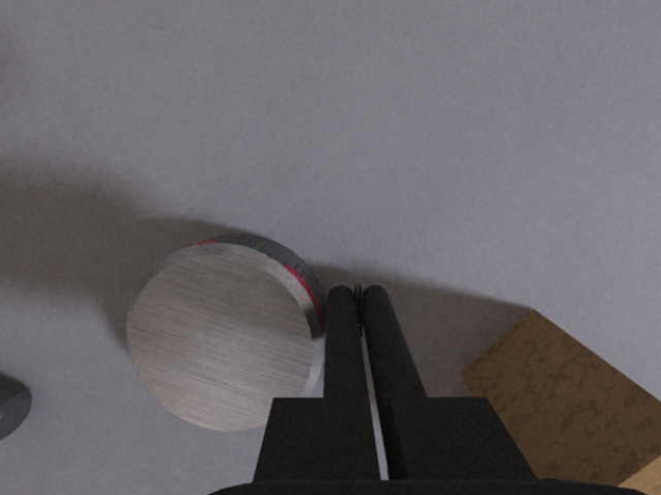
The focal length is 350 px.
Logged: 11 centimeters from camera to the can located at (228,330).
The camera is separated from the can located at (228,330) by 11 centimeters.
